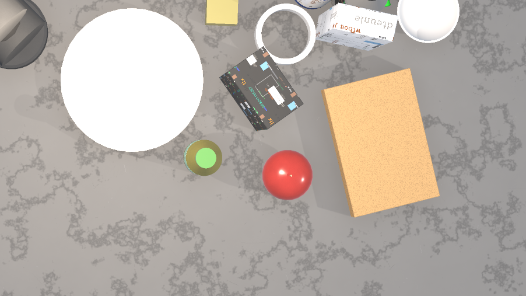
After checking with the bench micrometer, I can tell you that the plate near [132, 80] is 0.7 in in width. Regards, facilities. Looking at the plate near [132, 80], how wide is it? It looks closer to 0.7 ft, so I'd double-check that 0.7 in.
